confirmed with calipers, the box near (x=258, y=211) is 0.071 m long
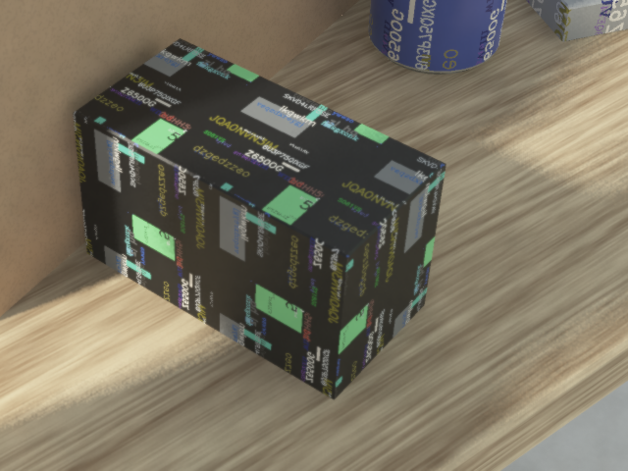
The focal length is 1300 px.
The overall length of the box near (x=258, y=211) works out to 0.071 m.
